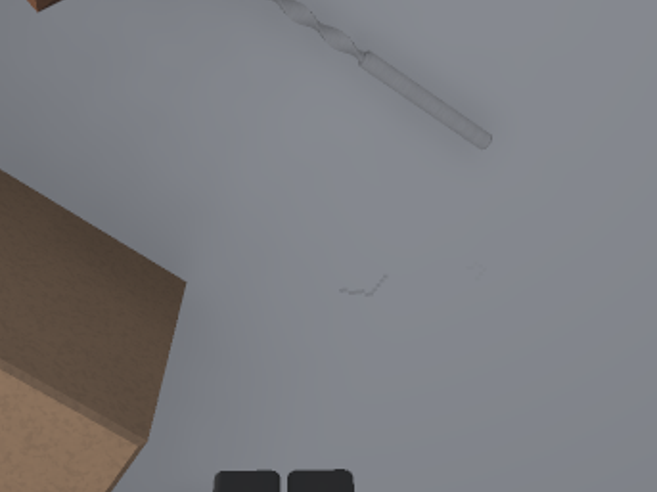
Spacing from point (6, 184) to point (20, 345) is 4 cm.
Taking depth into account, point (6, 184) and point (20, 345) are 4 cm apart.
